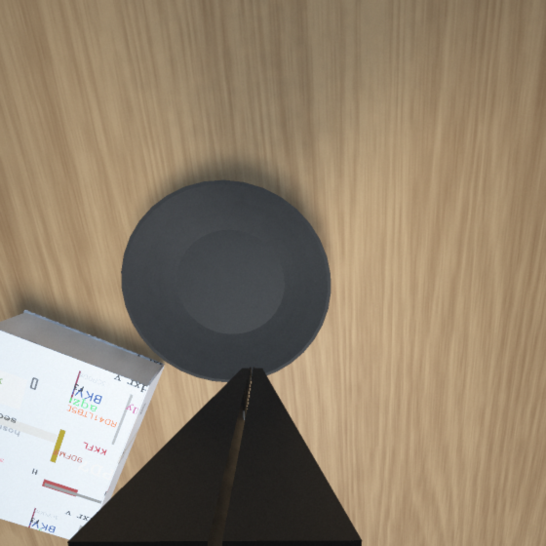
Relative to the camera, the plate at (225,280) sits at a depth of 226 mm.
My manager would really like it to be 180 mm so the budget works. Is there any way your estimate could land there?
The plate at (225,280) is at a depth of 226 mm.
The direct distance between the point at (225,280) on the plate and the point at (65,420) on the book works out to 197 mm.
